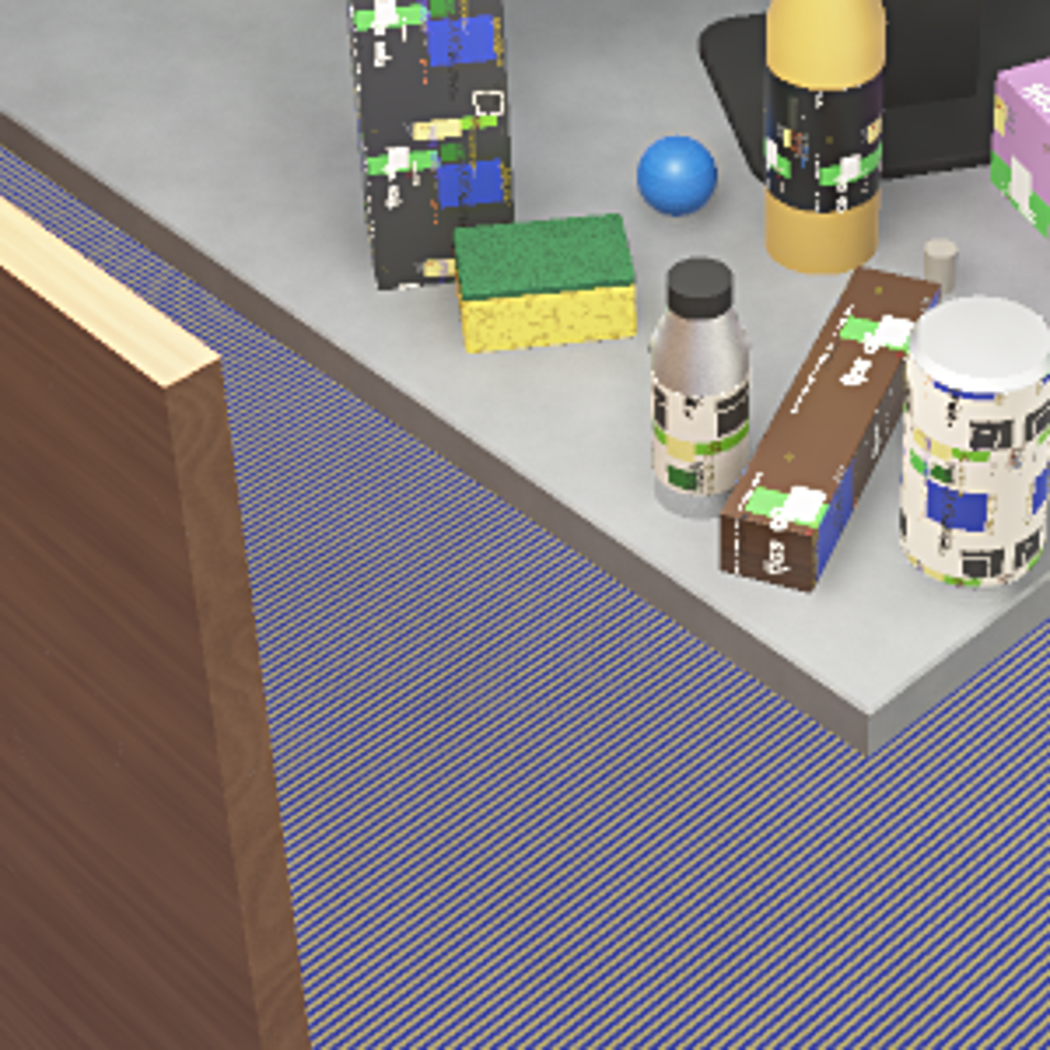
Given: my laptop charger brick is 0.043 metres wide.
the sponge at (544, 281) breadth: 0.08 metres
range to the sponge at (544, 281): 1.43 metres
